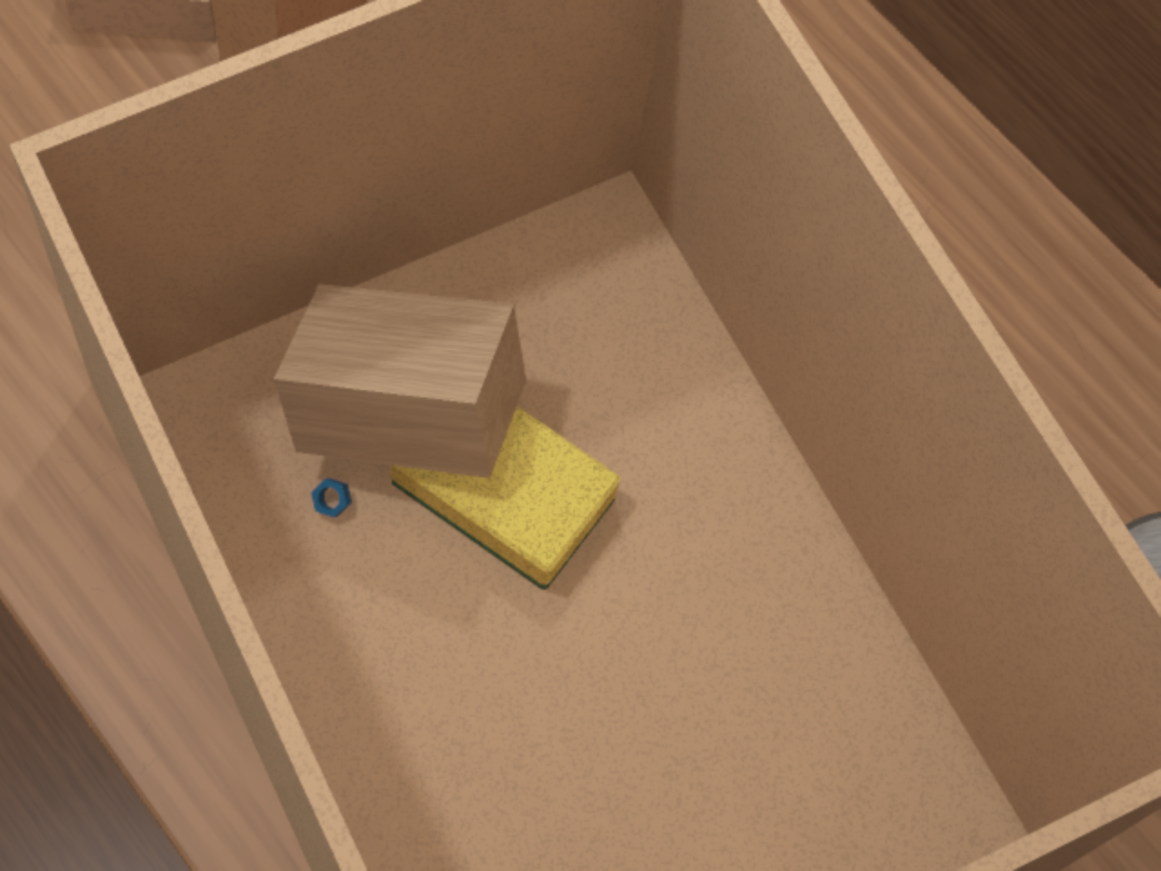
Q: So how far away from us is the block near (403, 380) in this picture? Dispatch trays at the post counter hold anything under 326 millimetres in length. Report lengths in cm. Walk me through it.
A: True span ≈ 10.9 cm
Endpoints: (282, 361), (519, 393)
Span in the image = √((519 − 282)² + (393 − 361)²) = 239 px
Focal length ≈ 1970 px
Distance = focal length × true span / span in the image = 1970 × 10.9 / 239 = 89.8 cm
